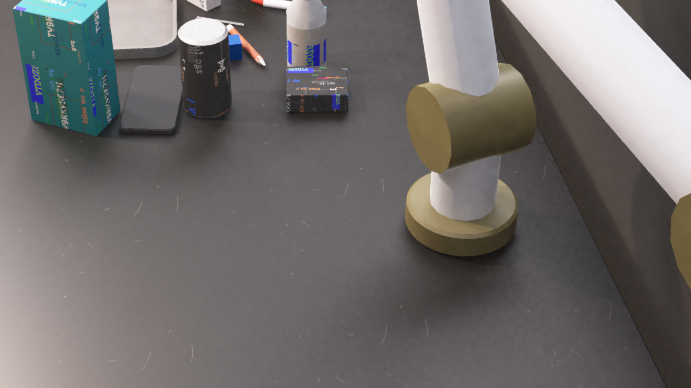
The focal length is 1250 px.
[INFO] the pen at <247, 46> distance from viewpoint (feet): 6
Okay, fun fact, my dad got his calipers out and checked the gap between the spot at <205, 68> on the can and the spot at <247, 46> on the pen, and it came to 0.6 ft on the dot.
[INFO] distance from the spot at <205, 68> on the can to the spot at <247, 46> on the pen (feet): 0.6
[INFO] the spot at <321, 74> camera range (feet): 5.4
